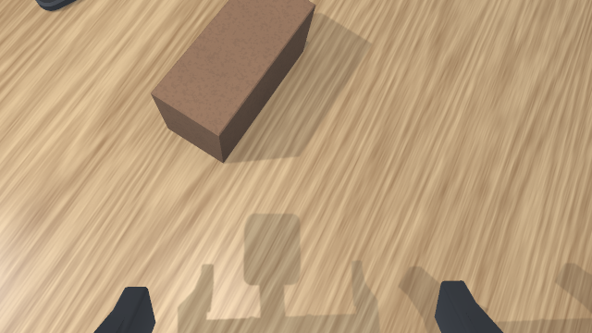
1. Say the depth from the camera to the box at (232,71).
Roughly 23.8 centimetres.
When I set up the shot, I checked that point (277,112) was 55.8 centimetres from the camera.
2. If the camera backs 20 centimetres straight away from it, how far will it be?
75.8 centimetres.
